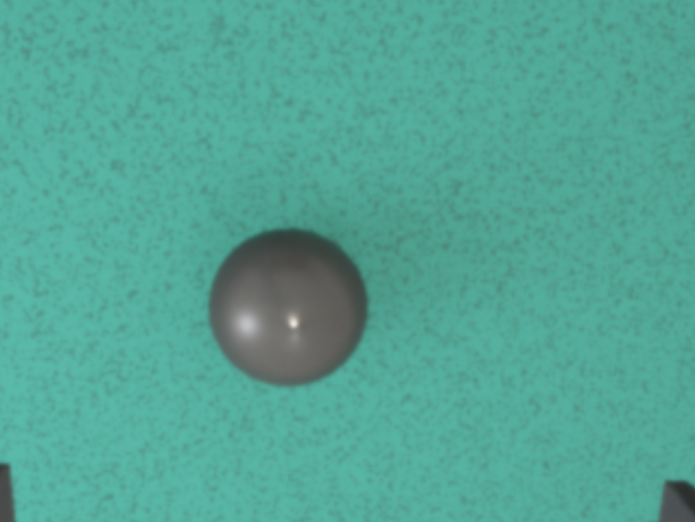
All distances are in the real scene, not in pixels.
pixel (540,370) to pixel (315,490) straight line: 0.09m
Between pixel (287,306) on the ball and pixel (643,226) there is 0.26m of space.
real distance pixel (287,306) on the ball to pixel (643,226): 0.26m
